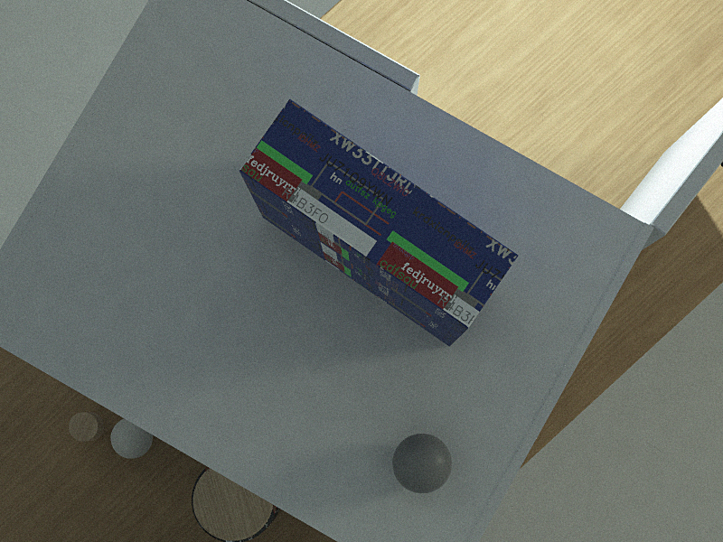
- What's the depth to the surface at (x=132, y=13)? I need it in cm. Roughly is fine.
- ~274 centimetres.
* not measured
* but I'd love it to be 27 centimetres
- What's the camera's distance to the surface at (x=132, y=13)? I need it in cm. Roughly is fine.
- ~274 centimetres.
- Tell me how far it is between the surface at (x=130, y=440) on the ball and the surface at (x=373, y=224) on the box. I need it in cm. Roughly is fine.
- ~83 centimetres.
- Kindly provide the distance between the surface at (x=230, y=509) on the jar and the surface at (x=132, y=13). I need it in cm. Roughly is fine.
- ~134 centimetres.
